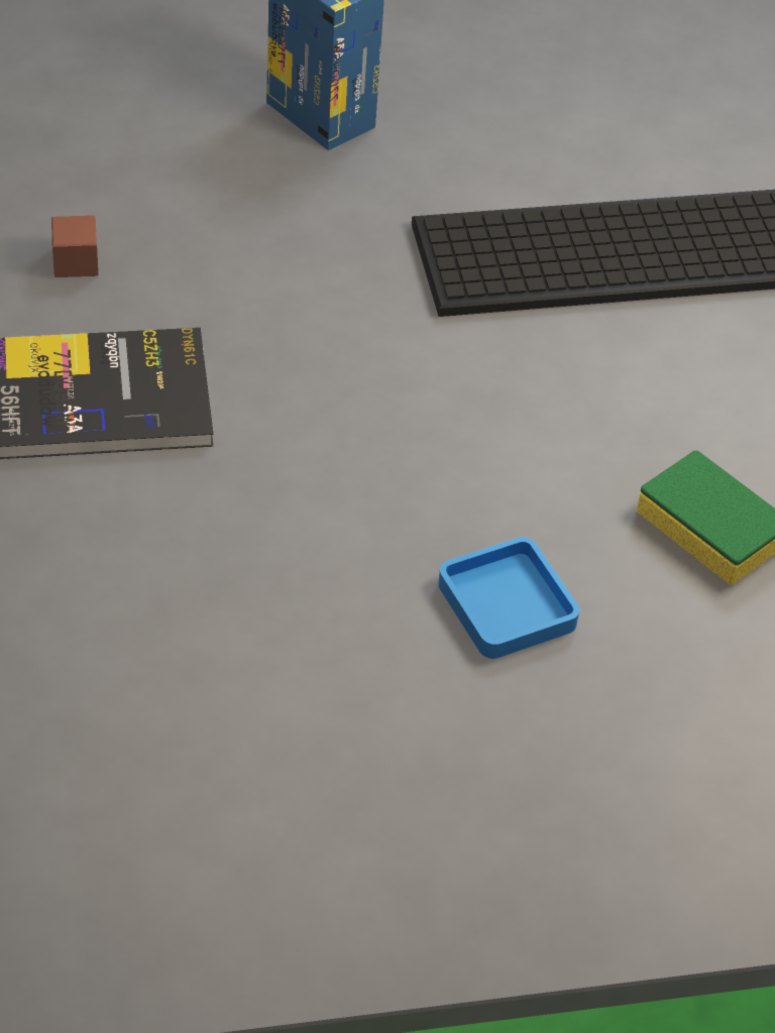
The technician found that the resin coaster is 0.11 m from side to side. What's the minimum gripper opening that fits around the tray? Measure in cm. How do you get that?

Distance ≈ 171.7 cm
Opposite edges: (457, 614), (560, 579)
Size in pixels = √((560 - 457)² + (614 - 579)²) = 109 px
Focal length ≈ 2150 px
Actual size = distance × size in pixels / focal length = 171.7 × 109 / 2150 = 8.7 cm
